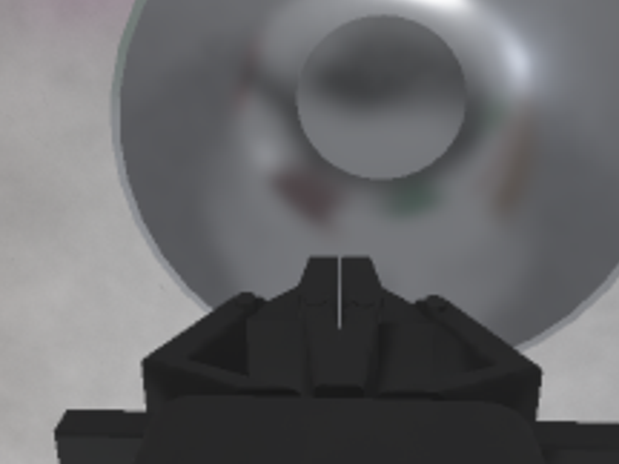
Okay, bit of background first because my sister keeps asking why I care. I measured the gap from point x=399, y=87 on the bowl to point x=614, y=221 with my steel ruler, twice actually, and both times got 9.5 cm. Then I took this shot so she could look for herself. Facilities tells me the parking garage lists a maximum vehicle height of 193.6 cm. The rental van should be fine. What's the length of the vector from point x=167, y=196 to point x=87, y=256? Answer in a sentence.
From point x=167, y=196 to point x=87, y=256 it is 10.1 cm.
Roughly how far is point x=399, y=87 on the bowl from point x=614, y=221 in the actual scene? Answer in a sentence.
In the real scene, point x=399, y=87 on the bowl and point x=614, y=221 are separated by 9.5 cm, point to point.
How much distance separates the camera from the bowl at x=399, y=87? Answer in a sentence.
Relative to the camera, the bowl at x=399, y=87 sits at a depth of 23 cm.
